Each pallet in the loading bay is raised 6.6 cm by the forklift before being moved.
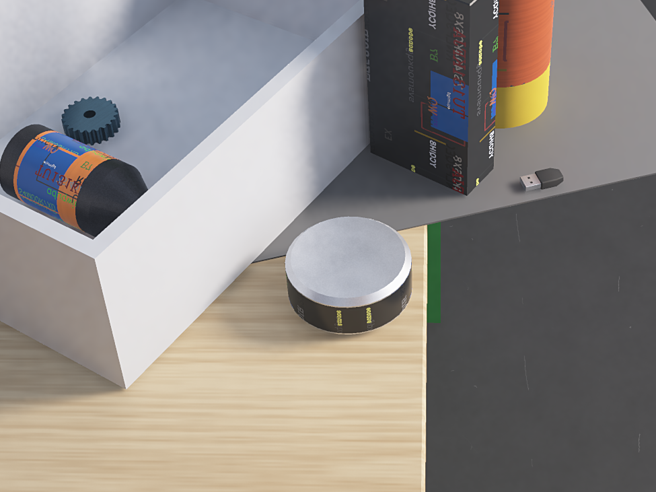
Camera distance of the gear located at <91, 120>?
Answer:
approximately 108.5 cm
